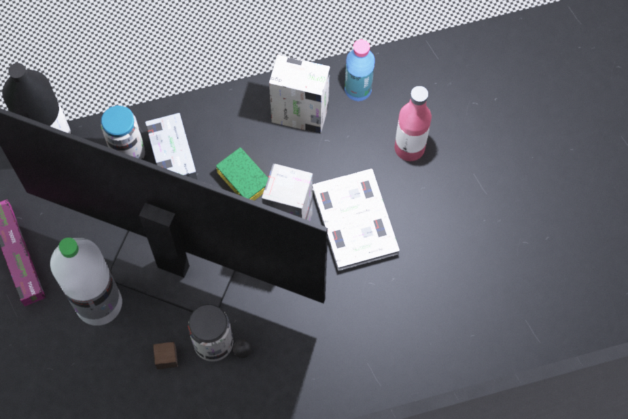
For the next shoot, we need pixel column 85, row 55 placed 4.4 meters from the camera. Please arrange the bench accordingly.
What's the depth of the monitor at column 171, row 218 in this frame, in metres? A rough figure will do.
2 meters

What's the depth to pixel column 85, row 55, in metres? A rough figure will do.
3.5 meters

